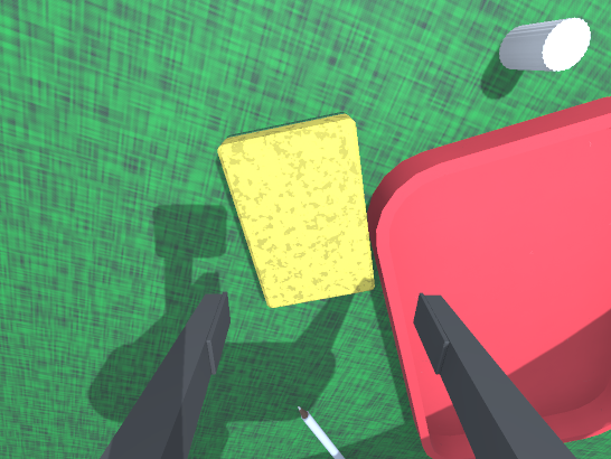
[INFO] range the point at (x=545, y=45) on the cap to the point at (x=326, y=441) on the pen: 0.33 m
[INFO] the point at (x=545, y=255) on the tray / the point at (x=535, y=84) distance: 0.11 m
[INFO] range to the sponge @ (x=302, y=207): 0.17 m
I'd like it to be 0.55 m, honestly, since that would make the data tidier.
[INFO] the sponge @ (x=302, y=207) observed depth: 0.17 m
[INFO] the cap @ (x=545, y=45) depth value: 0.13 m
